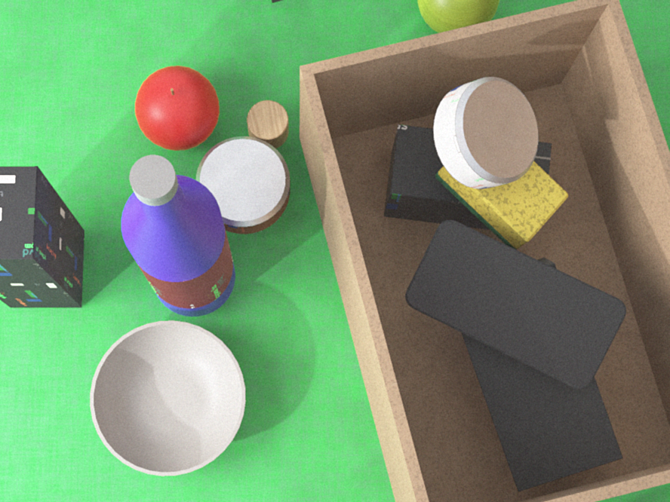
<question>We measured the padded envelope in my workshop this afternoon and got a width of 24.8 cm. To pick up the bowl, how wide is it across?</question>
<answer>13.3 cm</answer>
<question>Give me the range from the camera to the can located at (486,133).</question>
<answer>88 cm</answer>
